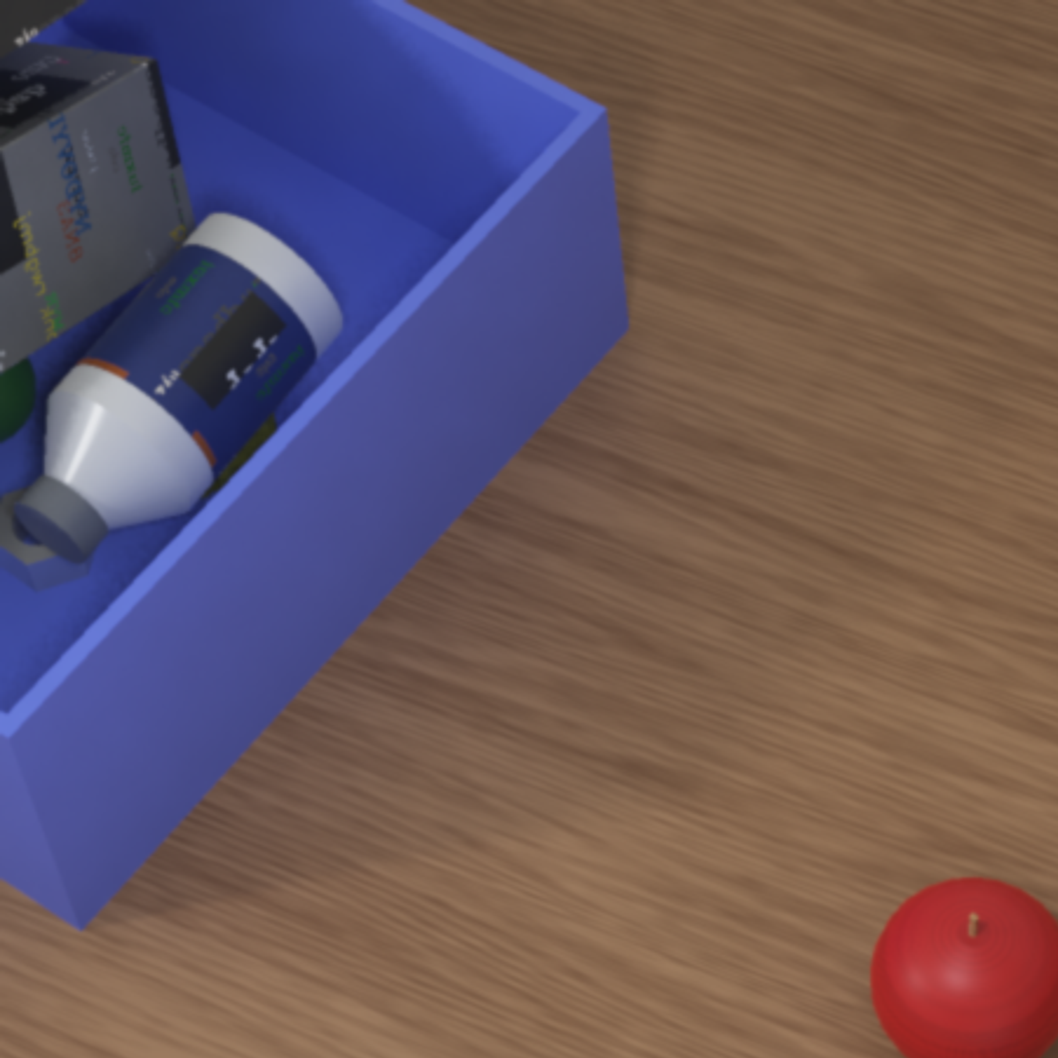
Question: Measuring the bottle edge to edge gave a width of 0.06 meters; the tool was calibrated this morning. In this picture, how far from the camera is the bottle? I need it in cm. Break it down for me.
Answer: Physical size ~ 6.0 cm (your figure)
Opposite edges: (98, 338), (234, 454)
Apparent size = sqrt((234 - 98)**2 + (454 - 338)**2) = 179 px
Focal length ~ 3830 px
Distance = focal length * physical size / apparent size = 3830 * 6.0 / 179 = 128.4 cm
